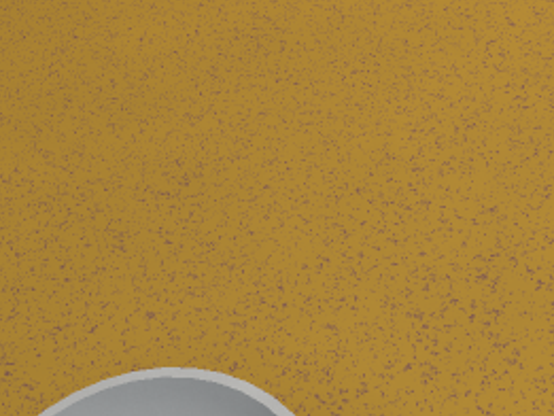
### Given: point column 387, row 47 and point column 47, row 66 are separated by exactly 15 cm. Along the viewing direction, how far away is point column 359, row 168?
30 cm.

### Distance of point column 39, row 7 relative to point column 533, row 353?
I get 30 cm.

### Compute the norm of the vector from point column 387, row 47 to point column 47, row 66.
That's given as 15 cm.

